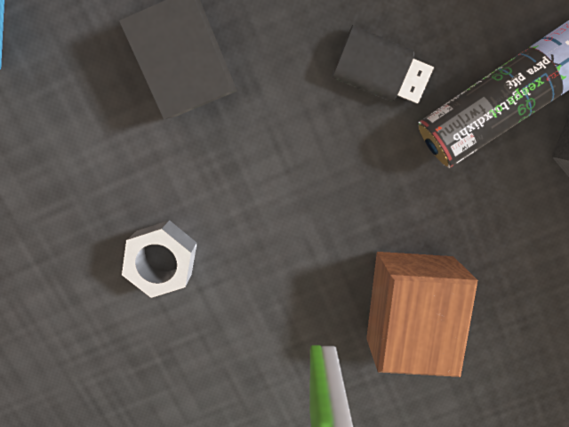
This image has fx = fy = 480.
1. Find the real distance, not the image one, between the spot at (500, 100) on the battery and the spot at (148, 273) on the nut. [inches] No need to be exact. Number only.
6
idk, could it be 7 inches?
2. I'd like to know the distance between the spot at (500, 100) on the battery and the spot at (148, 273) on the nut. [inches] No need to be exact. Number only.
6
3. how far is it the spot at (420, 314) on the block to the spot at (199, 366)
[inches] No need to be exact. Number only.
4
